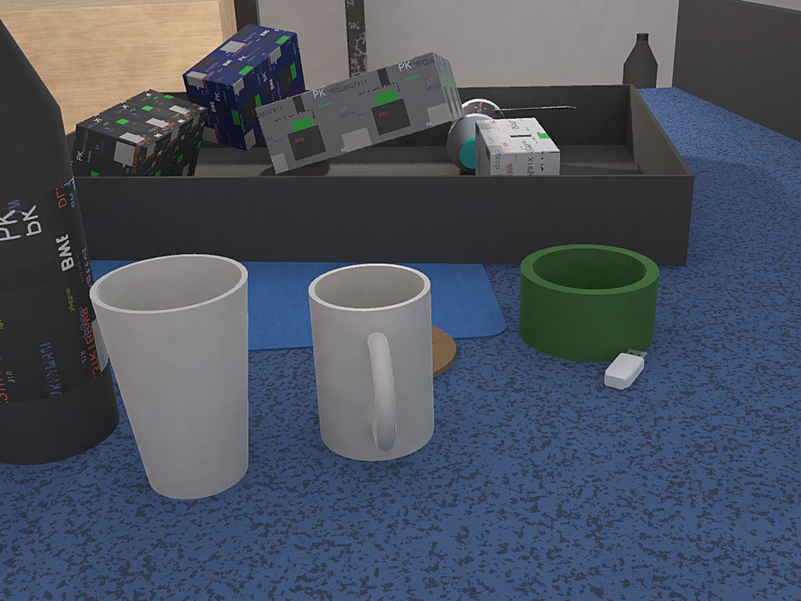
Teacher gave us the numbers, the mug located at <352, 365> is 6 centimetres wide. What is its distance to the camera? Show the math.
Physical size ≈ 6.0 cm (as stated)
Edges: (315, 364), (432, 360)
Size in the image = √((432 - 315)² + (364 - 360)²) = 117 px
Focal length ≈ 880 px
Distance from the camera = focal length · physical size / size in the image = 880 · 6.0 / 117 = 45.1 cm
